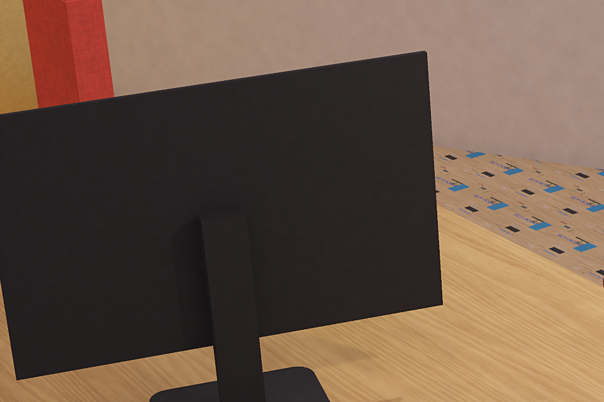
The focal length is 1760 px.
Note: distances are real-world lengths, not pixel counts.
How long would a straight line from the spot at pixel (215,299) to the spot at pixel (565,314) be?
They're about 1.8 ft apart.
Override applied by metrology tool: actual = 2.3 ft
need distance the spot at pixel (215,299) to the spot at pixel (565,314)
You said it's 2.3 ft.
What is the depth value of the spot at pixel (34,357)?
It's 9 ft away.
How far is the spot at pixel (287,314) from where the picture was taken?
The depth is 9.2 ft.
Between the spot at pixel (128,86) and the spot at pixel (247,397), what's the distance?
17.9 ft
